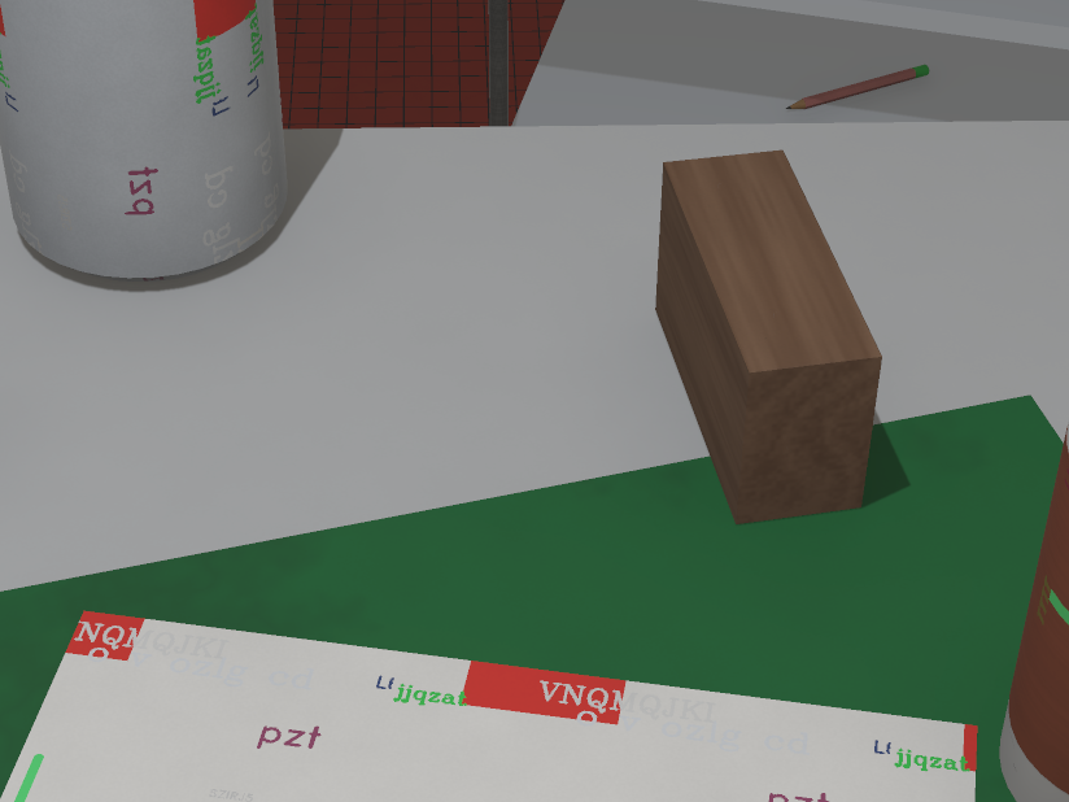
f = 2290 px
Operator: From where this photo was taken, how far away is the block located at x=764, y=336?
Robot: 54.5 cm
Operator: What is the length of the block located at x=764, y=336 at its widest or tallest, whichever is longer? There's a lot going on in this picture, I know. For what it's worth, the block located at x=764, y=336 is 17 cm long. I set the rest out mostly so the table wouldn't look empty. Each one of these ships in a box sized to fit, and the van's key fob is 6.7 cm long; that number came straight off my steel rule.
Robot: 17 cm
